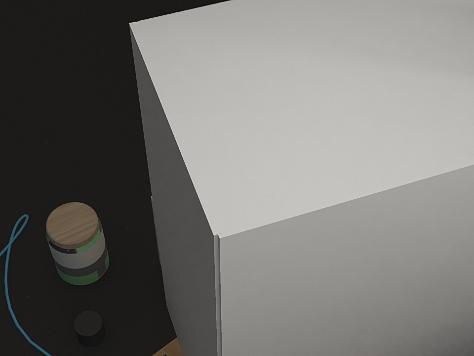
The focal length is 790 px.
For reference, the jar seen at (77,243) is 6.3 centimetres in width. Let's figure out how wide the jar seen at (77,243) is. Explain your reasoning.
Real size: about 6.3 cm (your figure)
There's nothing to calculate: the width is 6.3 cm.
